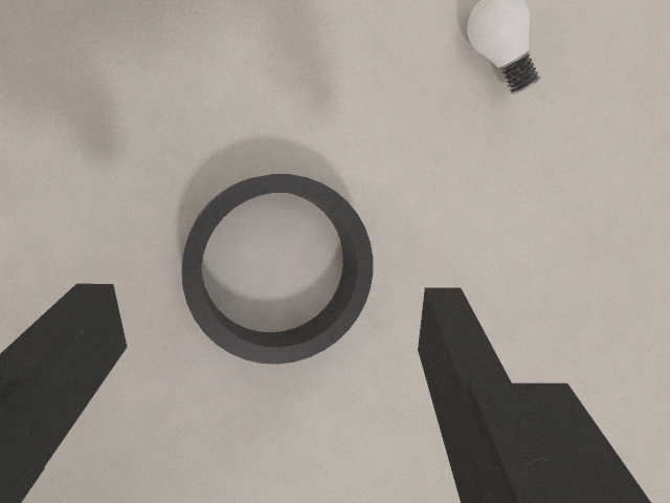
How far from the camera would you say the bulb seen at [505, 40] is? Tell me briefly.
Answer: Roughly 0.229 meters from the viewpoint.
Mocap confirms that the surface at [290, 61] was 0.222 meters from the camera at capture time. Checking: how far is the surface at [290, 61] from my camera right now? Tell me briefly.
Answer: The camera is 0.222 meters from the surface at [290, 61].
